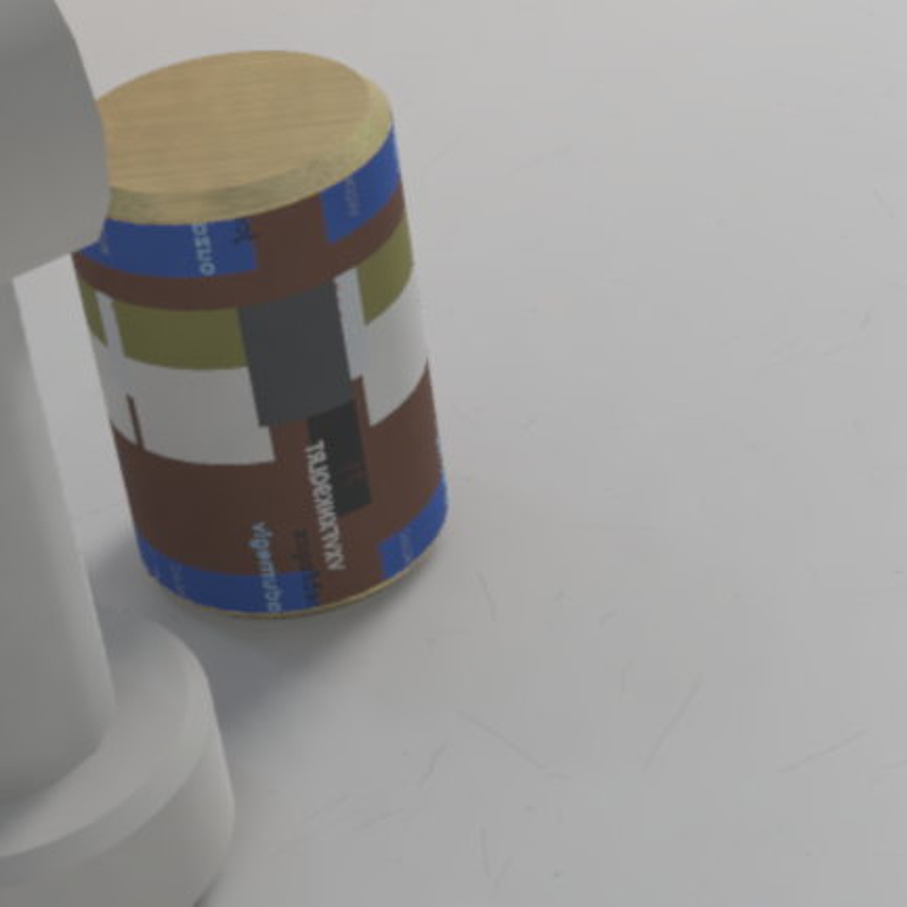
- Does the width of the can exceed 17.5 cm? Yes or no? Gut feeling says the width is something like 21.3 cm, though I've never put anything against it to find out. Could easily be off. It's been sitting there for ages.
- No.
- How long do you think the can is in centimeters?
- Somewhere around 12.6 cm.
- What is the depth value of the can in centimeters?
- 50.2 cm.
